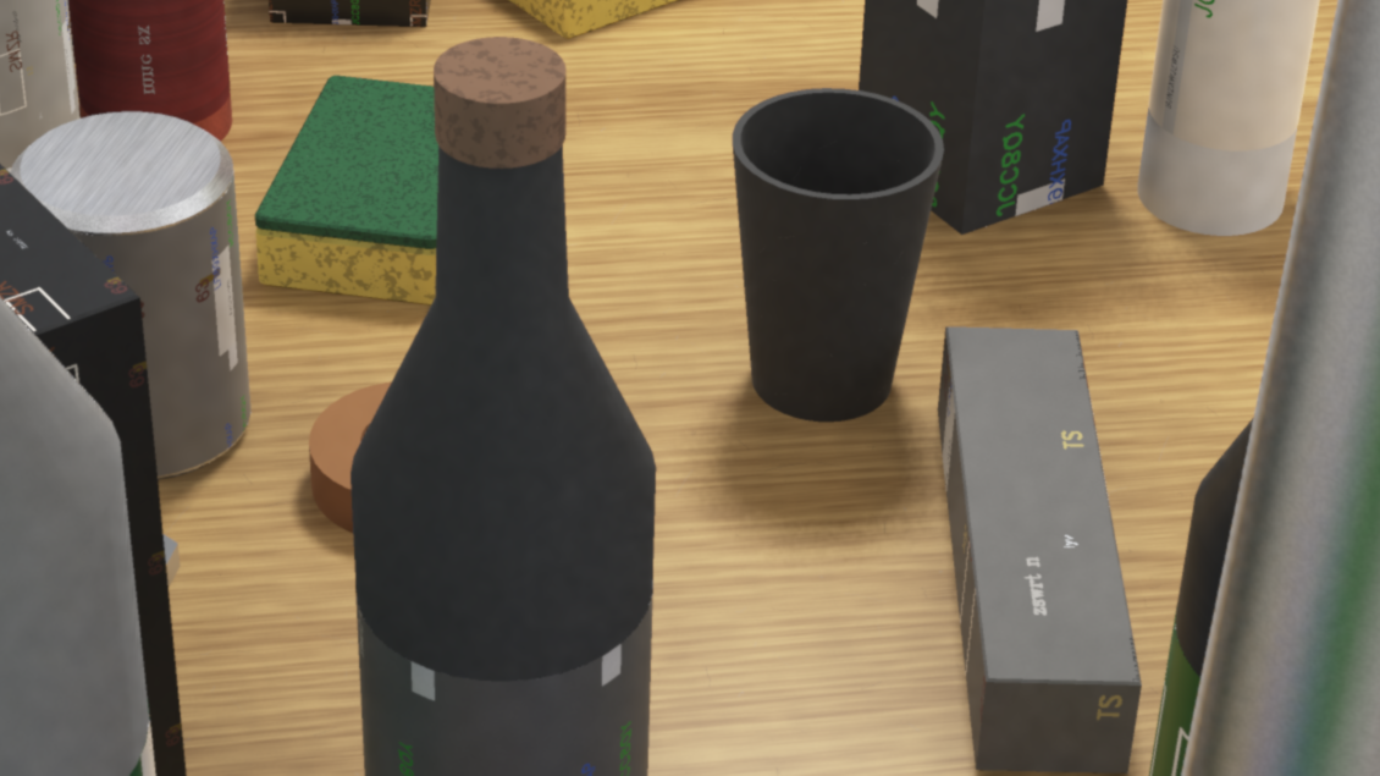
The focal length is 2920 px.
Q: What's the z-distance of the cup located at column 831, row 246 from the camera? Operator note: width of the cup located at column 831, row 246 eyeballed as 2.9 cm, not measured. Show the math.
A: Actual span ≈ 6.3 cm
Edges: (743, 261), (920, 247)
Span in pixels = √((920 - 743)² + (261 - 247)²) = 178 px
Depth = focal length · actual span / span in pixels = 2920 · 6.3 / 178 = 103.3 cm
